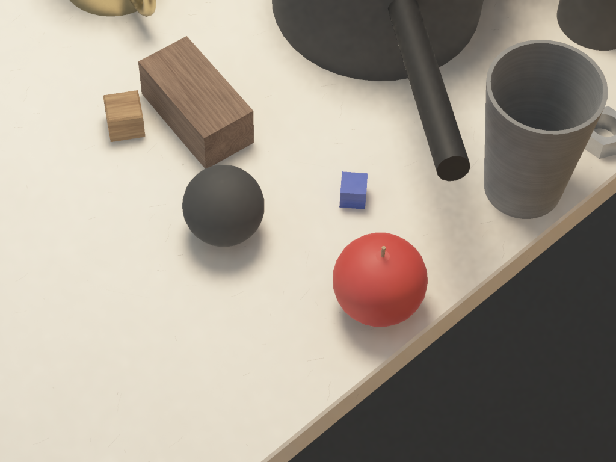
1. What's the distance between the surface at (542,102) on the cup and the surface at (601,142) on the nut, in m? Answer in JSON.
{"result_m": 0.065}
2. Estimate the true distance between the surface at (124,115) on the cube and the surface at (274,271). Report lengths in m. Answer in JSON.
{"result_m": 0.16}
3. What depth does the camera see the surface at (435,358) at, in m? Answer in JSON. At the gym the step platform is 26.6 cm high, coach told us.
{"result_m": 1.915}
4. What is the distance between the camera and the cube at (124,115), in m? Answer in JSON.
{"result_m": 1.084}
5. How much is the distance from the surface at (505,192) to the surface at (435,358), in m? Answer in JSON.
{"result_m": 0.885}
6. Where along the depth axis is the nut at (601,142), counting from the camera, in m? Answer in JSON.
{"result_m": 1.091}
